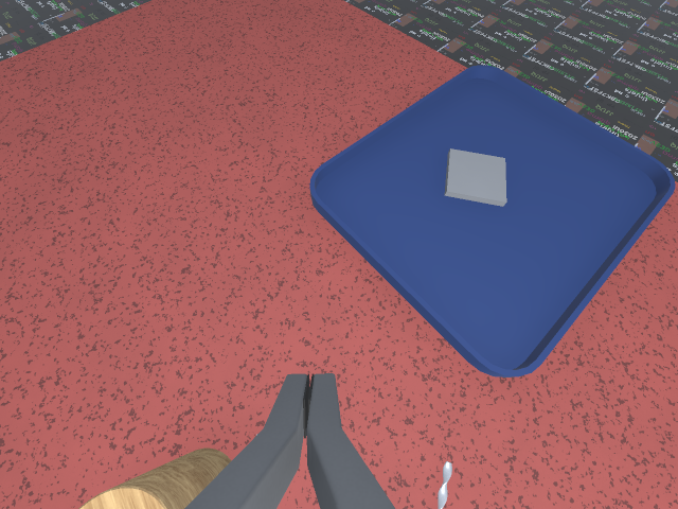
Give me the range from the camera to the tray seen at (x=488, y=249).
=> 0.271 m
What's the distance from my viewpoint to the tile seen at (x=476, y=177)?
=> 0.299 m
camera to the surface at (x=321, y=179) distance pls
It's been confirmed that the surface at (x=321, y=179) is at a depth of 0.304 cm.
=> Roughly 0.304 m. The 0.304 cm figure must have the wrong number or unit.
